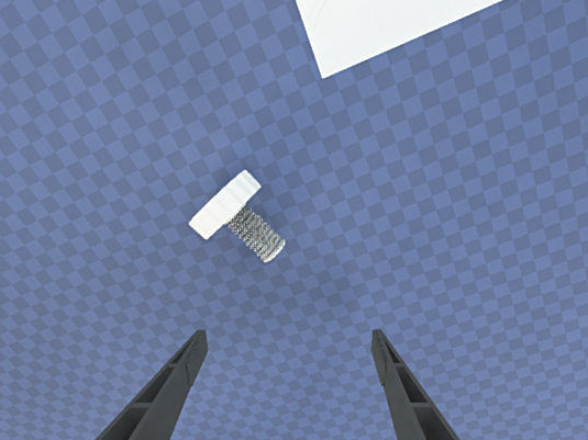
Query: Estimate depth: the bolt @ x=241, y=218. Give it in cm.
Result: 14.4
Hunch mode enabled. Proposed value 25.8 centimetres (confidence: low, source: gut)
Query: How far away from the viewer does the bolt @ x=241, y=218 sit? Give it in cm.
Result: 14.4
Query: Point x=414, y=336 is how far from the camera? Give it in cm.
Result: 18.7
